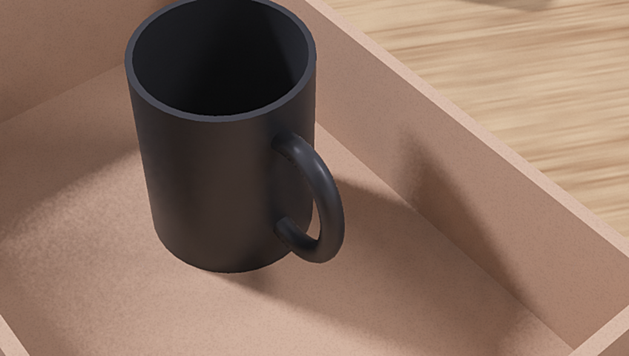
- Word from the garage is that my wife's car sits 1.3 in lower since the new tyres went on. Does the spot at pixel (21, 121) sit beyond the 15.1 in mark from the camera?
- Yes
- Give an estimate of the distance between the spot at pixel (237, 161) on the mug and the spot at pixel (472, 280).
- 5 in
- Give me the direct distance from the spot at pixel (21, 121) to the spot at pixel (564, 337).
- 11.2 in
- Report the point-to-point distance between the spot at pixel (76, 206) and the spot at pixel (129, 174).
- 1.2 in
